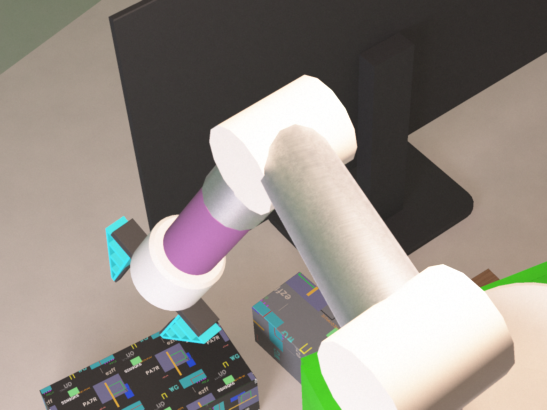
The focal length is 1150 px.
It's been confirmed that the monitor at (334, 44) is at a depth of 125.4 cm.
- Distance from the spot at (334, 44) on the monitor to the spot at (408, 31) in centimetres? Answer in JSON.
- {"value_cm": 11.7}
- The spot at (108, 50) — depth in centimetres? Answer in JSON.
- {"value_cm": 176}
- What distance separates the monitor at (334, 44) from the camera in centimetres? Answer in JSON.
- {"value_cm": 125.4}
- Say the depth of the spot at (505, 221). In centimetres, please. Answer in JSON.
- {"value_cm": 151}
